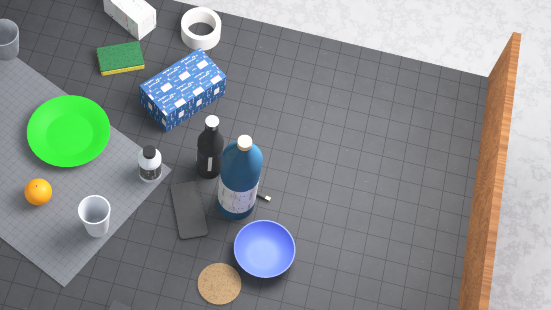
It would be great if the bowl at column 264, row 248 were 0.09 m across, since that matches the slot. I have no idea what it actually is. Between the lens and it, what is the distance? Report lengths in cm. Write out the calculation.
Actual span ≈ 14.0 cm
Edges: (233, 248), (295, 248)
Span in pixels = 295 − 233 = 62 px
Focal length ≈ 930 px
Depth = focal length × actual span / span in pixels = 930 × 14.0 / 62 = 210.0 cm
